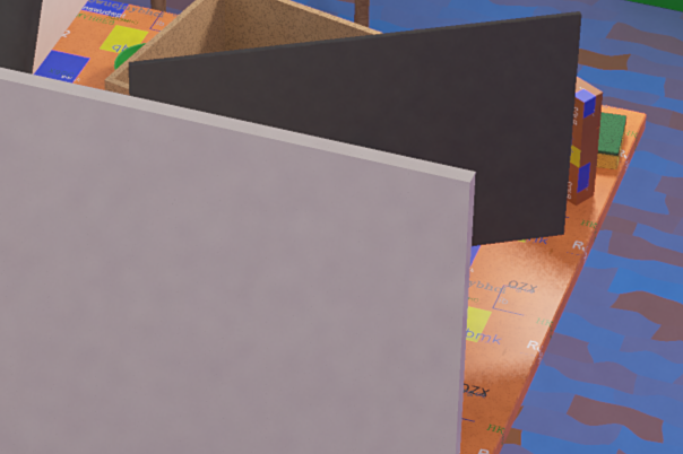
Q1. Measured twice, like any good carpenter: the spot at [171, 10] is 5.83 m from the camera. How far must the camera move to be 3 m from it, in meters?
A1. 2.83 m

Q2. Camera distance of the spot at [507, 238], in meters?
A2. 3.94 m

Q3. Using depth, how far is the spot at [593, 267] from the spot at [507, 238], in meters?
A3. 1.32 m

